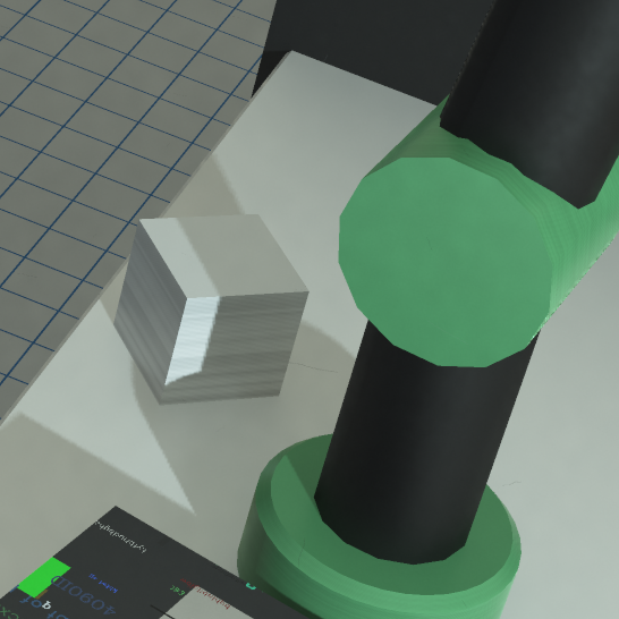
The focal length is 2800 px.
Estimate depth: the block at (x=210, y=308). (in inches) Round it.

37 inches

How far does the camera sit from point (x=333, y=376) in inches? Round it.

40 inches

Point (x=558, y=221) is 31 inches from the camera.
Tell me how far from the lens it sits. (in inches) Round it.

31 inches

